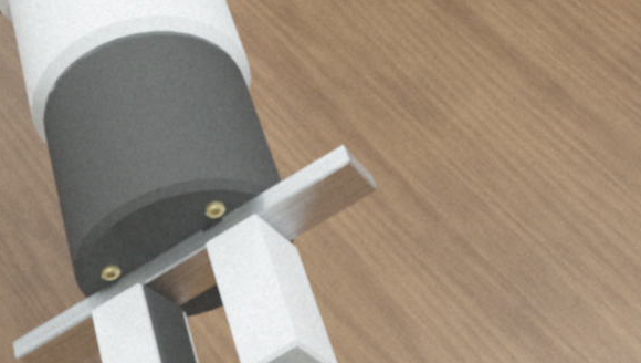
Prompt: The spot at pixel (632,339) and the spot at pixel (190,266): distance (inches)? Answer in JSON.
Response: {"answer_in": 11.2}

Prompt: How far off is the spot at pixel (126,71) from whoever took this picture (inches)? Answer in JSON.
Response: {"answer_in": 12.4}

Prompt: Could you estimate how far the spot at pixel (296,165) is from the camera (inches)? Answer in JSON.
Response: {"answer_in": 23.7}

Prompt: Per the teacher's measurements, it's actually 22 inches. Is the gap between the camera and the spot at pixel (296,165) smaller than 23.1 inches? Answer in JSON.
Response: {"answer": true}

